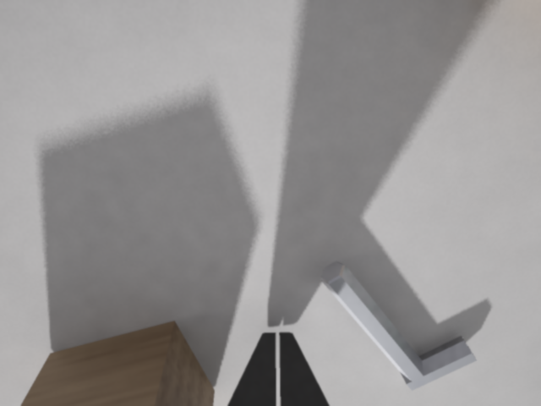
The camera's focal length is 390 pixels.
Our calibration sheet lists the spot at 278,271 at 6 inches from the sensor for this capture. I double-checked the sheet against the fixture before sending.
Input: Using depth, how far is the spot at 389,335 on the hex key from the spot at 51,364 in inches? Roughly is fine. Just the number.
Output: 5
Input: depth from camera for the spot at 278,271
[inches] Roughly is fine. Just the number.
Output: 6
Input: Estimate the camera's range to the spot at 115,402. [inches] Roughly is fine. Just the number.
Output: 5
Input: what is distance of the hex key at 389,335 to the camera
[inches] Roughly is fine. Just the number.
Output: 6
